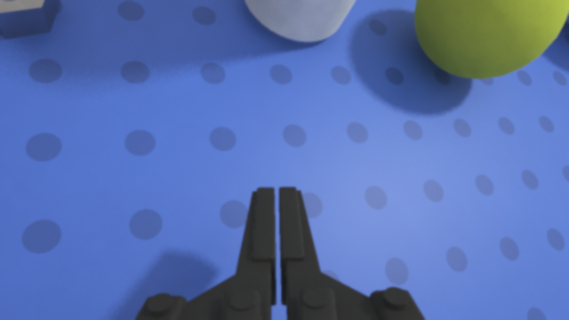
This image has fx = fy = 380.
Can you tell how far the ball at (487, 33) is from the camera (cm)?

Roughly 16.4 centimeters

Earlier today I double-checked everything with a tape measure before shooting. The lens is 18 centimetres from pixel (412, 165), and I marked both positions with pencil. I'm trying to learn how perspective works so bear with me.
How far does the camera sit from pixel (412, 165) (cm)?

18 centimeters

